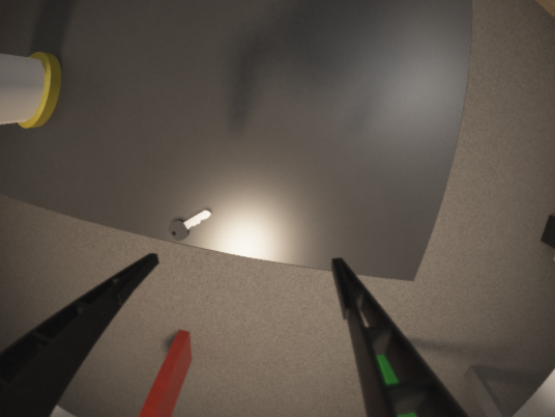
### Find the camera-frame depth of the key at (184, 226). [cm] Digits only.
23

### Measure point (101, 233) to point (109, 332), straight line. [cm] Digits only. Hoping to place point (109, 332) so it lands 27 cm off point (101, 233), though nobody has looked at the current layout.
82.3

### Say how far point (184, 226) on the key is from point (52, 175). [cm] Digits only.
19.1

